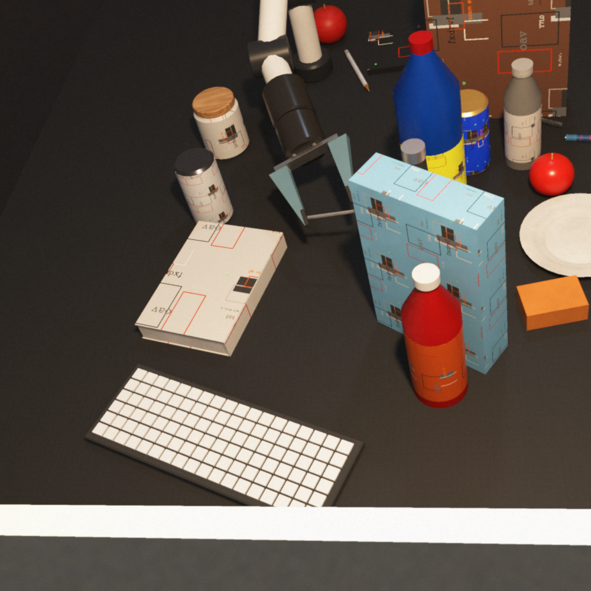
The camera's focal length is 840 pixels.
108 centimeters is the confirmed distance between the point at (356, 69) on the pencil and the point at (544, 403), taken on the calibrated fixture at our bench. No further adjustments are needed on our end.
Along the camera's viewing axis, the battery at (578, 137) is 179 centimeters out.
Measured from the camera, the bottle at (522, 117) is 167 centimeters away.
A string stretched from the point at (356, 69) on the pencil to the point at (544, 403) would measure 108 centimeters.
